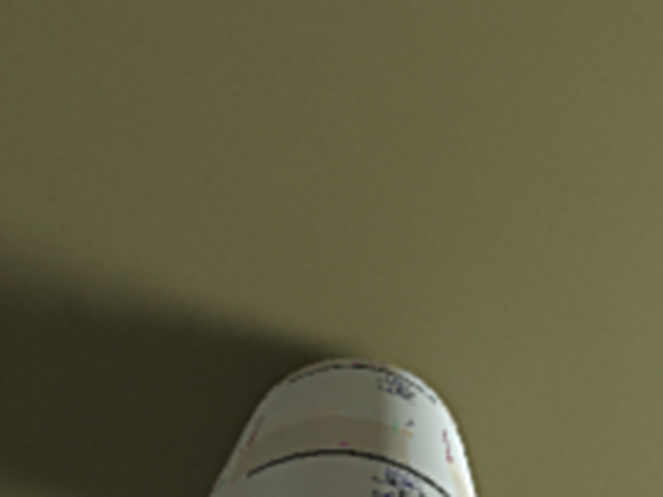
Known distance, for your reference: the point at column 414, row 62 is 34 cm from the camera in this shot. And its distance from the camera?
34 cm

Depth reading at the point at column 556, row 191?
34.1 cm

